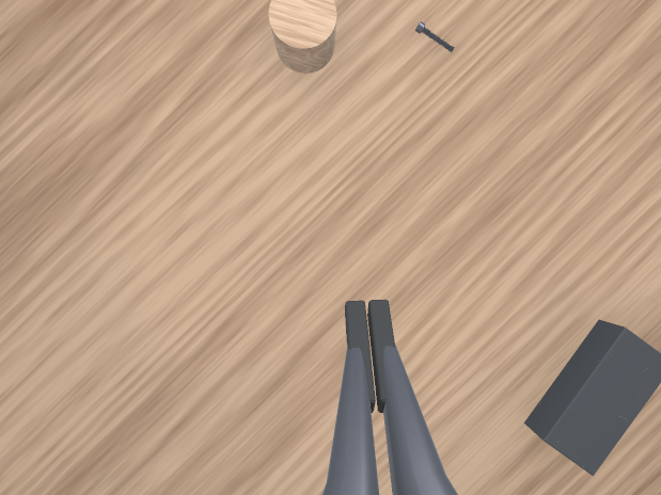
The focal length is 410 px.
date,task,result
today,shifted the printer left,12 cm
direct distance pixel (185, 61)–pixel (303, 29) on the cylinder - 8.4 cm
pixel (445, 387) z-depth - 26.7 cm
